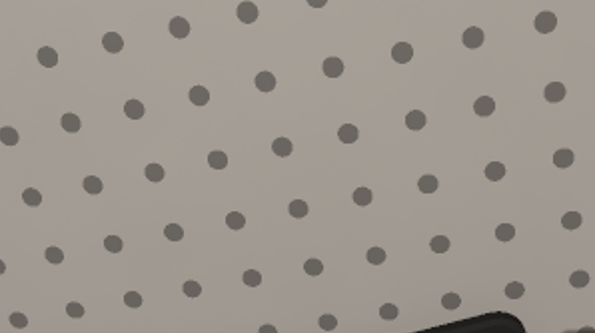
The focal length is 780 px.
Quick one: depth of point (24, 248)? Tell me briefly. Somewhere near 27.8 cm.
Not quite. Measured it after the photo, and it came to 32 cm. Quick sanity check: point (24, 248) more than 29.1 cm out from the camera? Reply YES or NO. YES
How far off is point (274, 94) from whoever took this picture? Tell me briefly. The depth is 28.9 cm.
